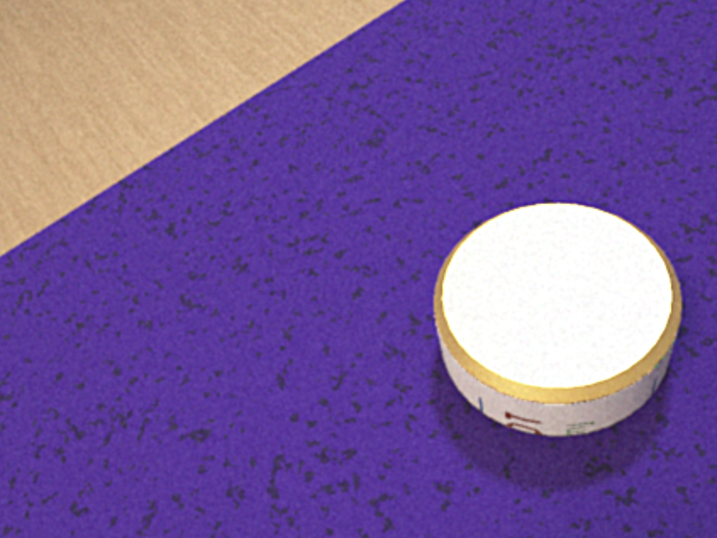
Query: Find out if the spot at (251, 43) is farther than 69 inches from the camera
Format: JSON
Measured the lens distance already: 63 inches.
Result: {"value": false}
